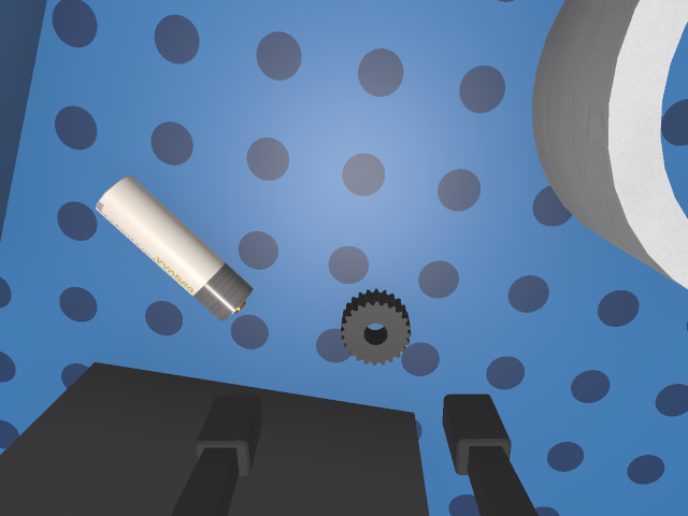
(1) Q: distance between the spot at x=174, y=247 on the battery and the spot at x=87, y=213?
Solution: 1.4 inches
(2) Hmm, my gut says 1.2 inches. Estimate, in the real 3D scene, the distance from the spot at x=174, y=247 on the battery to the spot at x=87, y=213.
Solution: 1.4 inches
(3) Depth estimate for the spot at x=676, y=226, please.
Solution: 4.1 inches
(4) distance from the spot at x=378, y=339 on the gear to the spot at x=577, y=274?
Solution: 2.6 inches
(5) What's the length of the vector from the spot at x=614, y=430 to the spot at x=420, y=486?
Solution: 3.1 inches
